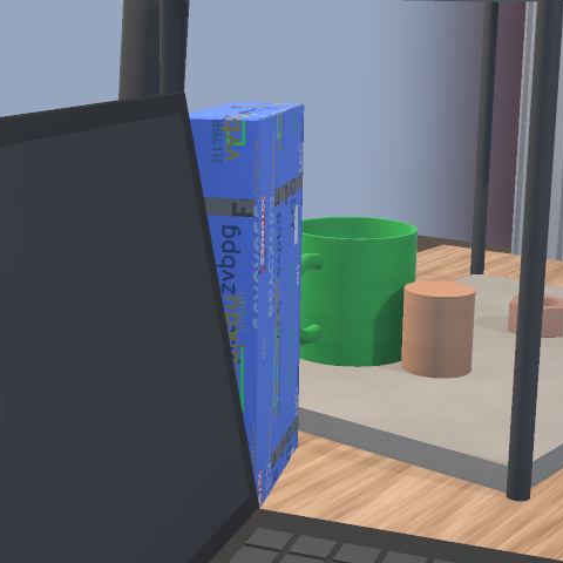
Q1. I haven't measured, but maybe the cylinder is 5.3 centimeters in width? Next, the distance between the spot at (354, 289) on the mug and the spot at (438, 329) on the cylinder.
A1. Roughly 5.6 centimeters in a straight line.

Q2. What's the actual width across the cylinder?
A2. Close to 4.2 centimeters.

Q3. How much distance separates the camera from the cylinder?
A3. 68.4 centimeters.

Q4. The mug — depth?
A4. Roughly 70.2 centimeters from the viewpoint.

